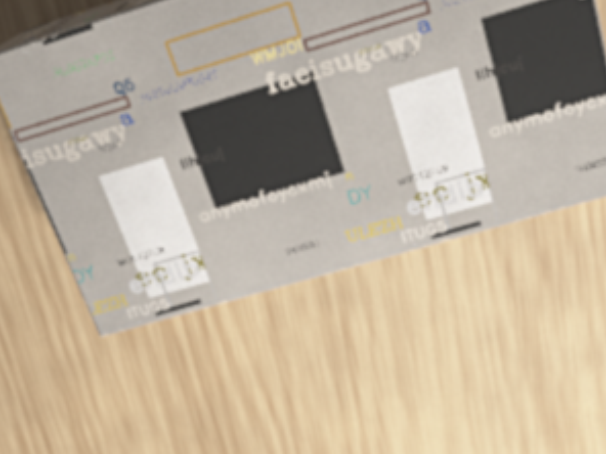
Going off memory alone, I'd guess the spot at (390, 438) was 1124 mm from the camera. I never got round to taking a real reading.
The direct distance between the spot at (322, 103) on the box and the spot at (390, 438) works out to 155 mm.
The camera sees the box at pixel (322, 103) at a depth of 281 mm.
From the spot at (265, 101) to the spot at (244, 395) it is 137 mm.
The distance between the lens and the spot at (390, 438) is 378 mm.
